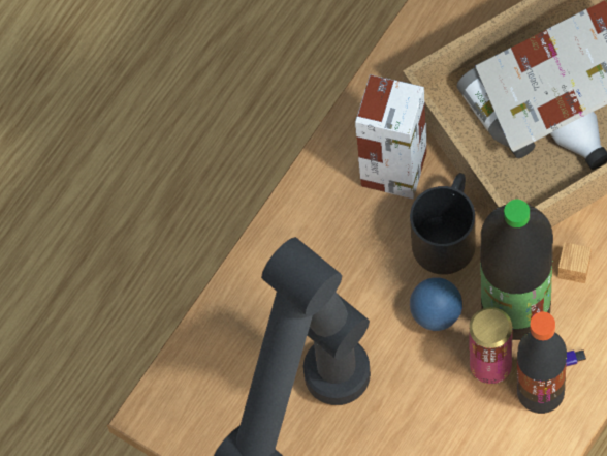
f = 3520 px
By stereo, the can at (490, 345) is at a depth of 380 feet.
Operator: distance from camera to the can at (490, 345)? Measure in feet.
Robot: I think there's been a mix-up: it looks like 14 feet, not 380 feet.
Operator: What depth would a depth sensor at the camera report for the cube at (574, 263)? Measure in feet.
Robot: 15 feet
